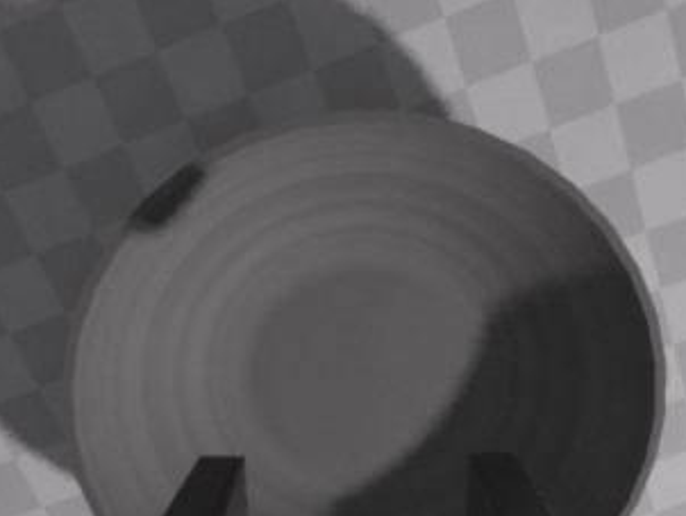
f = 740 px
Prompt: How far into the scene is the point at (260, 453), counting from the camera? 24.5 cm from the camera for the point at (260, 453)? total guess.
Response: Around 24.6 cm.

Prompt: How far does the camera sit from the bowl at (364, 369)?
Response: Around 24 cm.

